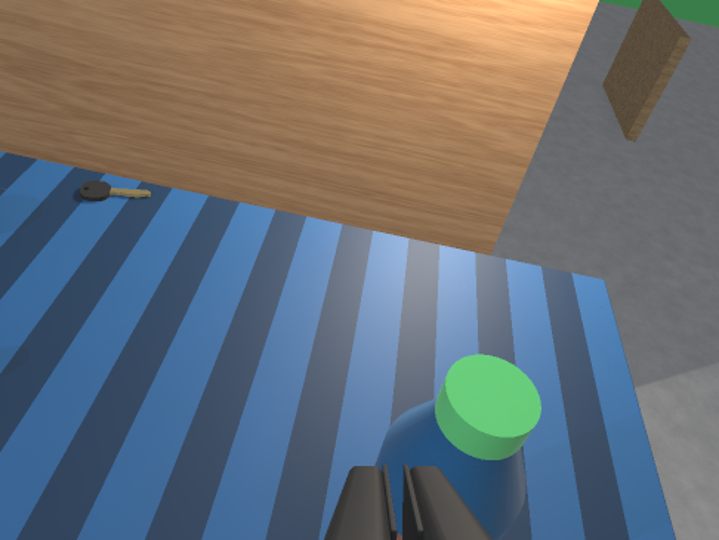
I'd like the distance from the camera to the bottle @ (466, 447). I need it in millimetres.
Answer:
177 mm
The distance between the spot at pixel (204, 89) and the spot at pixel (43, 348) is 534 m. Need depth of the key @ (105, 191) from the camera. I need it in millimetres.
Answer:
436 mm
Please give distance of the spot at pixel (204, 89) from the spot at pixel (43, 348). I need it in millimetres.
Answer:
534 m can't be right. It looks like about 534 mm.
